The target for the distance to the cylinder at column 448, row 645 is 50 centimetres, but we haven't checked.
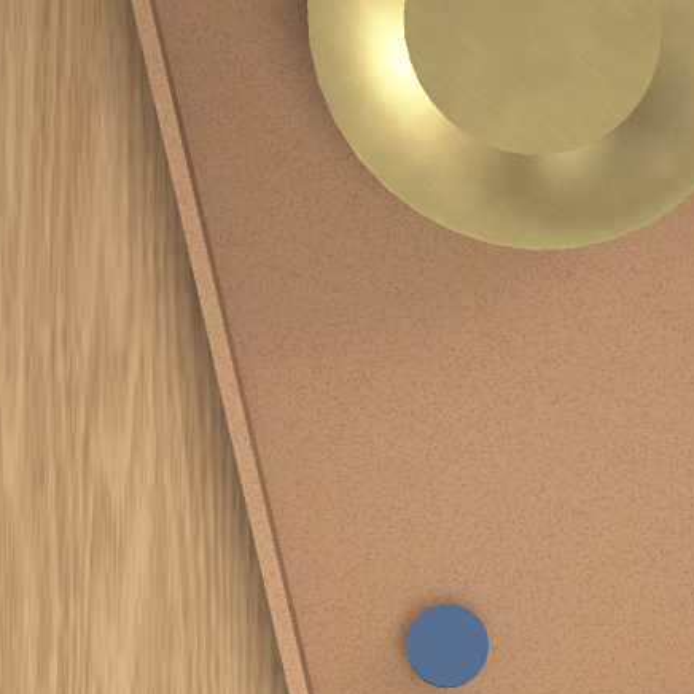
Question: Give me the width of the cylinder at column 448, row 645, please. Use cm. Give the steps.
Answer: Distance: about 119.9 cm
Edge pixels: (406, 645), (487, 645)
Apparent size = 487 - 406 = 81 px
Focal length: about 2620 px
True size = distance * apparent size / focal length = 119.9 * 81 / 2620 = 3.7 cm
